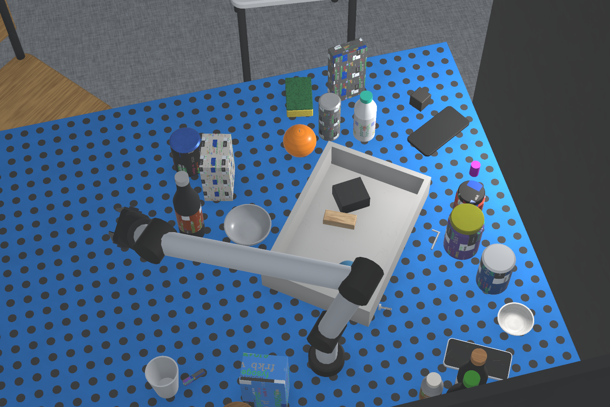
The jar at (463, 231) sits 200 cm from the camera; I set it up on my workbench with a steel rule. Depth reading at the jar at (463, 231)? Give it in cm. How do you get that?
Depth = 200.0 cm, as given
No estimate is needed, so the answer is 200.0 cm.
